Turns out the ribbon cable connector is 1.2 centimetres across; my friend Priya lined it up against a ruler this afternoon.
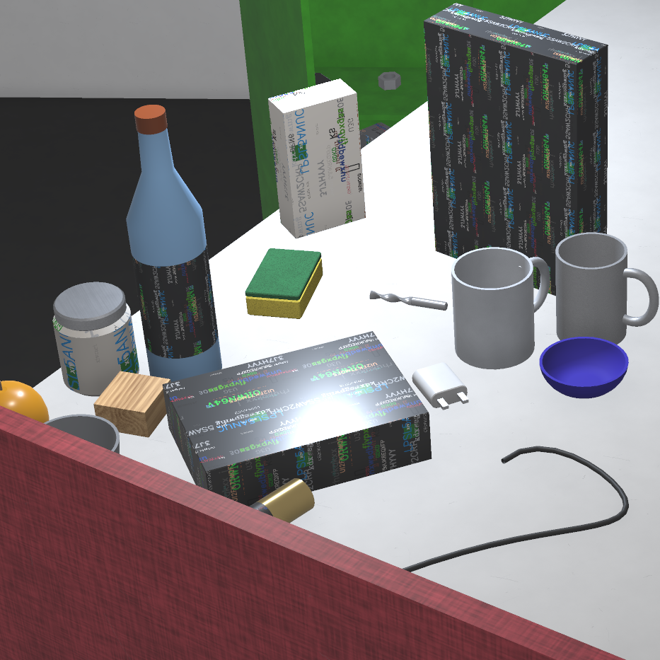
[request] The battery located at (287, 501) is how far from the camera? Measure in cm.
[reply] I'd say 175 cm.
